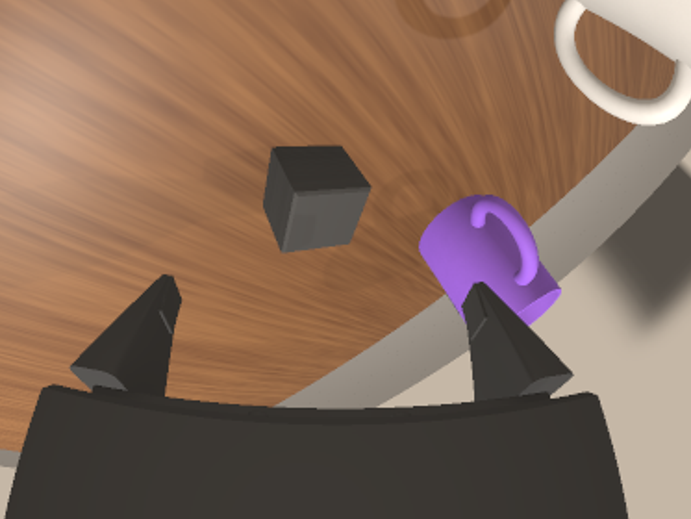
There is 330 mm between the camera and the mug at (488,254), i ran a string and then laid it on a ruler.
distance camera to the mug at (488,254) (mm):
330
